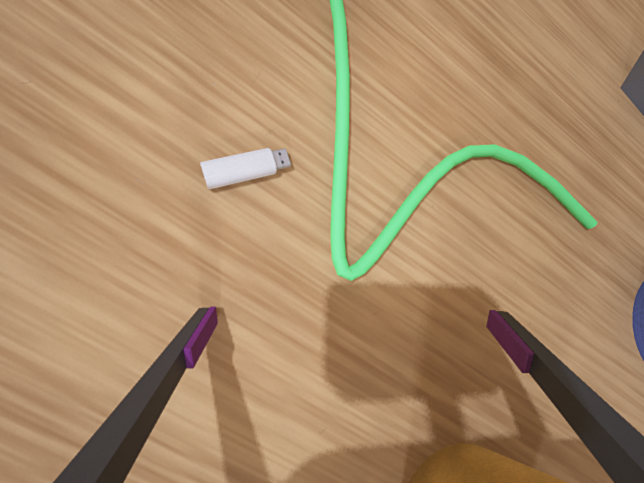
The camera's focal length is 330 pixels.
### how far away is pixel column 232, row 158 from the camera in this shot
5.2in.

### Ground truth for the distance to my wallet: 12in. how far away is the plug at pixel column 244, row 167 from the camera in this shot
5.3in.

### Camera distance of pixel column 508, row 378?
6.6in.

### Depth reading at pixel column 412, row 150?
6.5in.

